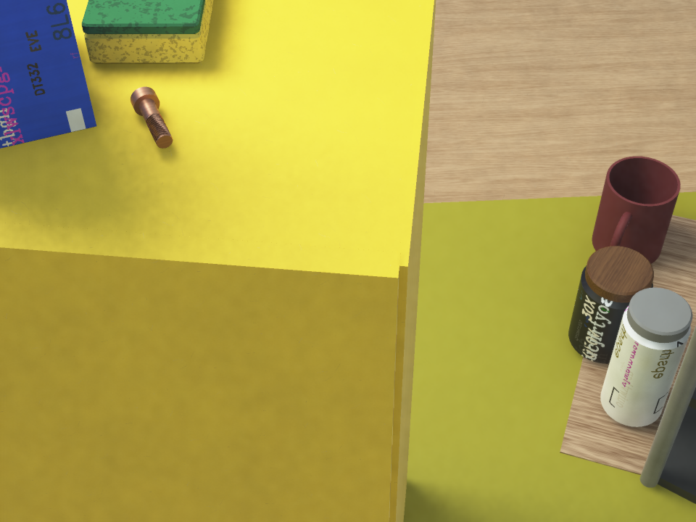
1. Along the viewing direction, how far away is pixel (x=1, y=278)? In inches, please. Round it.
18 inches
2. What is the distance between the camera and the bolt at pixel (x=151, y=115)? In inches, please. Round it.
19 inches
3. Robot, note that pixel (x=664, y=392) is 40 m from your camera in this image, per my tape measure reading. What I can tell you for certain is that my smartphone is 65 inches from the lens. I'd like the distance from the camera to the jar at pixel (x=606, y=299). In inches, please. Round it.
41 inches
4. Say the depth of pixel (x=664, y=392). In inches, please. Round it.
That 40 m doesn't fit this picture. I'd estimate 40 inches.
